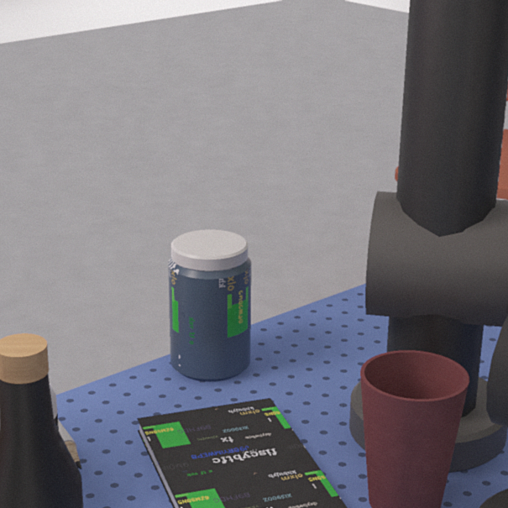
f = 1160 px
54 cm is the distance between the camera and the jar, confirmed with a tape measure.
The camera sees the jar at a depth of 54 cm.
